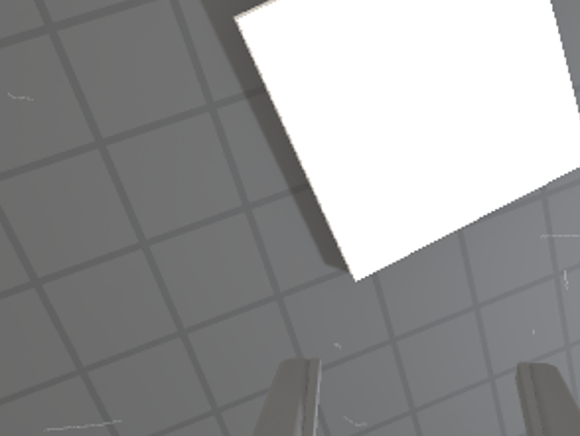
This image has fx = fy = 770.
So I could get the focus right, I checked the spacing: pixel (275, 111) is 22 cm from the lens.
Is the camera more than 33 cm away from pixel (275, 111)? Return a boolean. False
